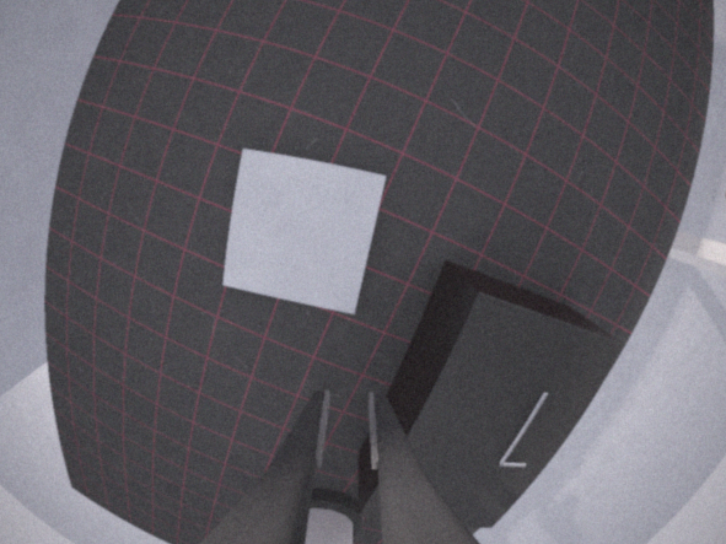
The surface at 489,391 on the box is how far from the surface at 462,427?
0.03 m
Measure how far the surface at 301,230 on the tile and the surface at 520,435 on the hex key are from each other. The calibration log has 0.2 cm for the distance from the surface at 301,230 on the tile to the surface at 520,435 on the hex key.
Roughly 0.204 m. The 0.2 cm figure must have the wrong number or unit.
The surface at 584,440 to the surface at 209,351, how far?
1.945 m
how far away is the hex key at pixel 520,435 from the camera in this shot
0.192 m
